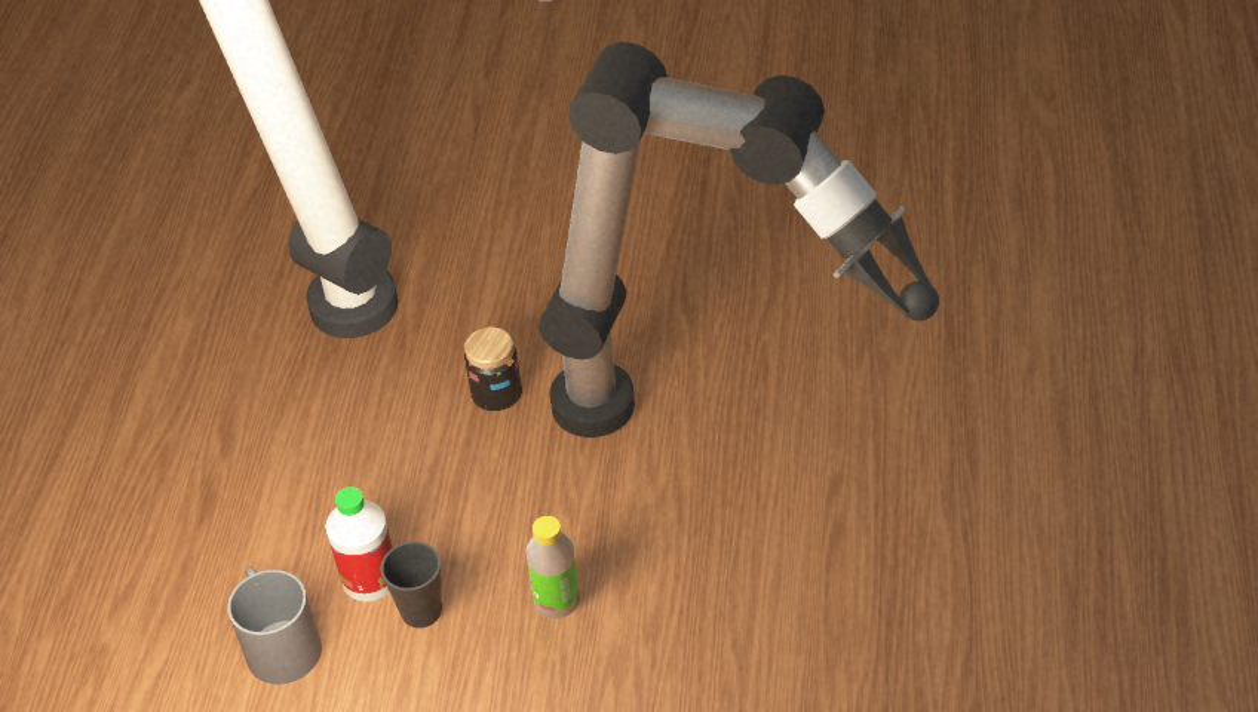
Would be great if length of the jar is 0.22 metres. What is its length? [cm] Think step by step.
Depth: about 225.7 cm
Edge pixels: (486, 328), (499, 409)
Apparent span = sqrt((499 - 486)^2 + (409 - 328)^2) = 82 px
Focal length: about 1840 px
True span = depth * apparent span / focal length = 225.7 * 82 / 1840 = 10.1 cm
